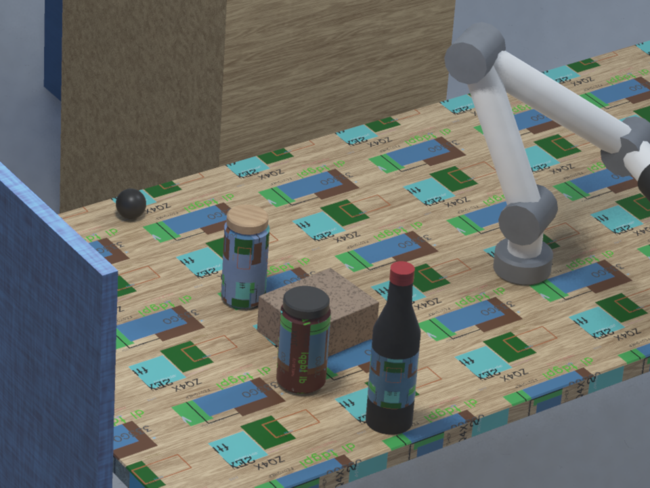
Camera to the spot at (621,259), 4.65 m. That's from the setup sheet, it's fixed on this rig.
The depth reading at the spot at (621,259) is 4.65 m.
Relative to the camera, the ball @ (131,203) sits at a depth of 4.63 m.
